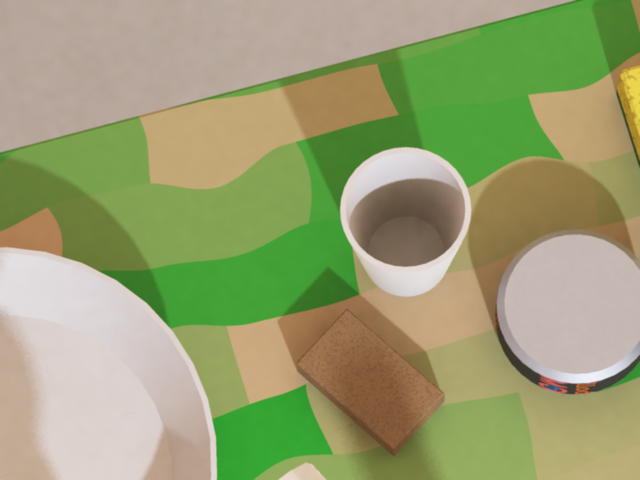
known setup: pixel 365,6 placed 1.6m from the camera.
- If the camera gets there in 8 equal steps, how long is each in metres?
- 0.2m
